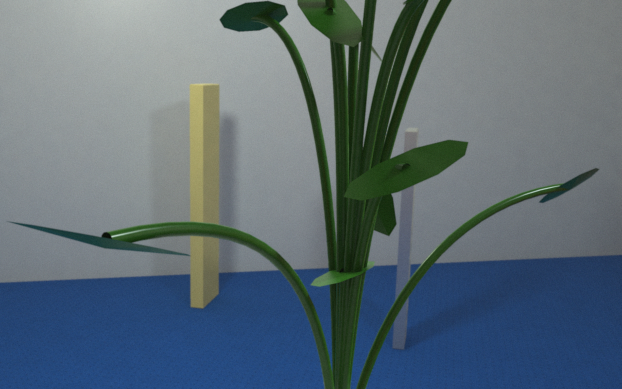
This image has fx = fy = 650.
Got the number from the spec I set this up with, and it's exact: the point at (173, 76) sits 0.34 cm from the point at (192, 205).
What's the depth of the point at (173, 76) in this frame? 308.4 cm
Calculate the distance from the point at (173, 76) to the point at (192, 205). Roughly 71.6 cm. The 0.34 cm figure must have the wrong number or unit.
